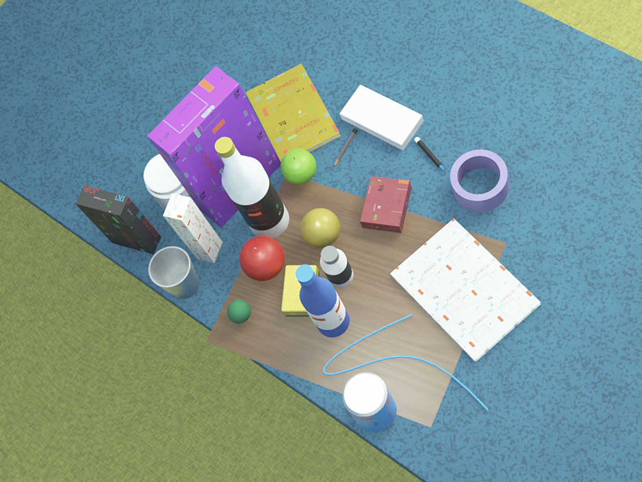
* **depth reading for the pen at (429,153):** 2.18 m
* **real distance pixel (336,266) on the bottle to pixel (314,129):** 0.33 m
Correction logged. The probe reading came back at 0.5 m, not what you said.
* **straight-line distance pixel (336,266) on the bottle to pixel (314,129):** 0.5 m
